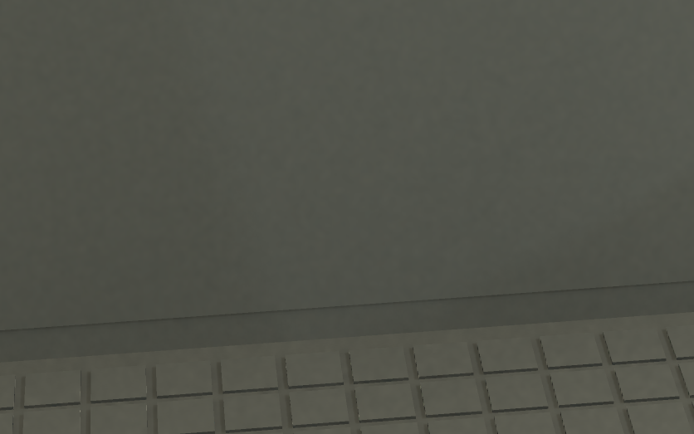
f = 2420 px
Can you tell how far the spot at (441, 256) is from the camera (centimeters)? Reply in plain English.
About 72.2 centimeters.
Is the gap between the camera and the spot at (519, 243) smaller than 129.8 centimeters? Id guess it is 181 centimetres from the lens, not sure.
yes
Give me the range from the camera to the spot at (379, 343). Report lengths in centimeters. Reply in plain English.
About 71.9 centimeters from the camera.
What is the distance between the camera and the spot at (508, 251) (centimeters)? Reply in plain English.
72.4 centimeters or so.
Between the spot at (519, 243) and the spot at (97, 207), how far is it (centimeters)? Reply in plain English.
Somewhere around 12.6 centimeters.
